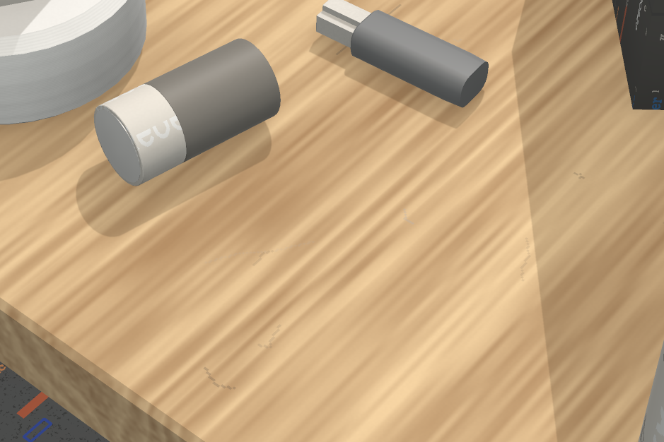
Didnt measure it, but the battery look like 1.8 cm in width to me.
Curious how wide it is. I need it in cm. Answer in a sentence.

In reality, the battery is 2.5 centimetres wide.

